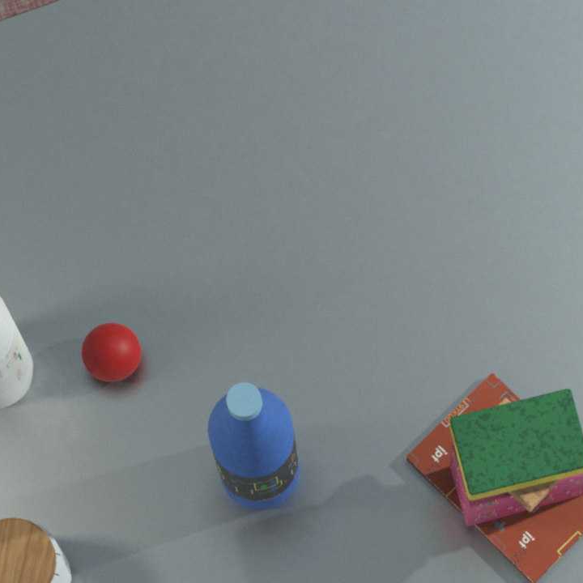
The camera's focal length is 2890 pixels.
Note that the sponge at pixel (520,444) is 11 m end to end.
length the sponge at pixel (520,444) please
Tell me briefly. About 11 centimetres, going by the photo. Is 11 m a typo?
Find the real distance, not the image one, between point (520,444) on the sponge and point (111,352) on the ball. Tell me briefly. I'd say 41 centimetres.
